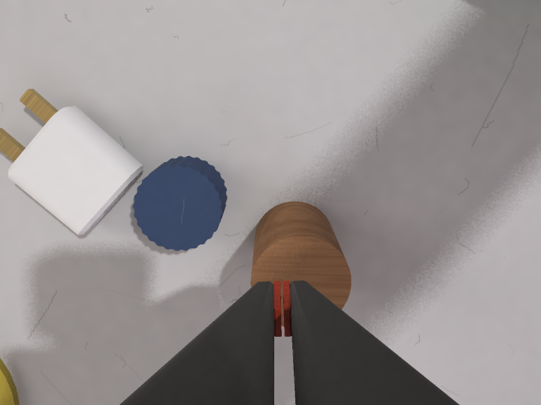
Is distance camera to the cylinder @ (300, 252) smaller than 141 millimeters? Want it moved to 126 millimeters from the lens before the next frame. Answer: no
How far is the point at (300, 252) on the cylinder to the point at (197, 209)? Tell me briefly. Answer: 48 millimeters or so.
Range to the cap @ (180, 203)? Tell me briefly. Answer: Maybe 189 millimeters.
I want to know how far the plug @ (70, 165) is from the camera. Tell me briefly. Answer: The depth is 191 millimeters.
